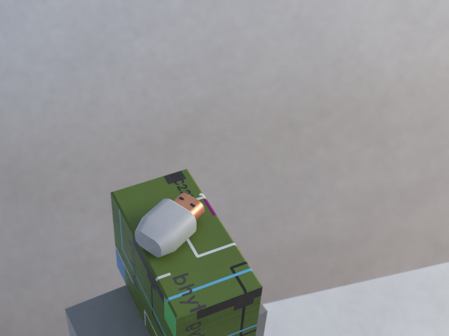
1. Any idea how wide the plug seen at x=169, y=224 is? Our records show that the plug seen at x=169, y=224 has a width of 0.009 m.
0.009 m.
